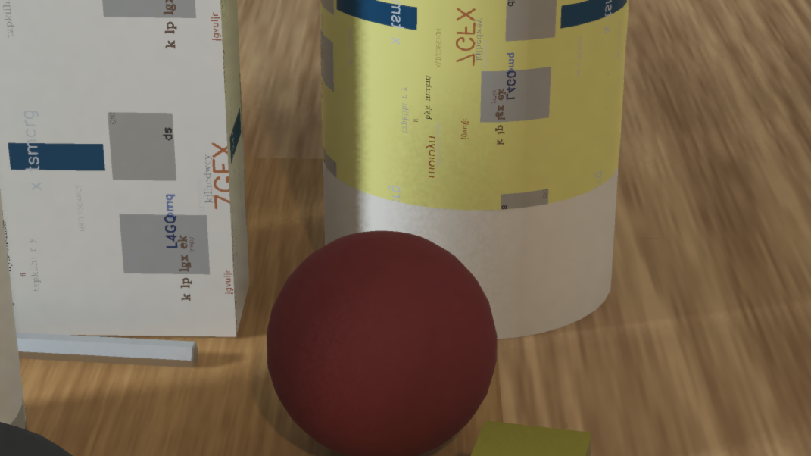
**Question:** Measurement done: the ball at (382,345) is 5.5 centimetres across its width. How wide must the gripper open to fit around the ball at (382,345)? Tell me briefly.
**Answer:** From what you told me, 5.5 centimetres.

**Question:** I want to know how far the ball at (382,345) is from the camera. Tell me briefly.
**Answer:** Depth: 39.3 centimetres.

